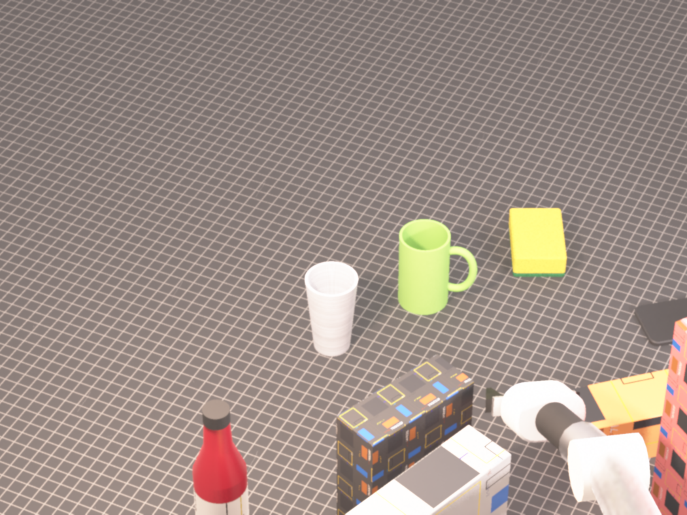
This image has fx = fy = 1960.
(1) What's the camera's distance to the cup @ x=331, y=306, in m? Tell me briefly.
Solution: Somewhere near 2.43 m.
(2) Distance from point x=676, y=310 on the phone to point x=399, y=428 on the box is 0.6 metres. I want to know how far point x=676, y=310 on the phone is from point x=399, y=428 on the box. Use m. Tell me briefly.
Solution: I get 0.6 m.
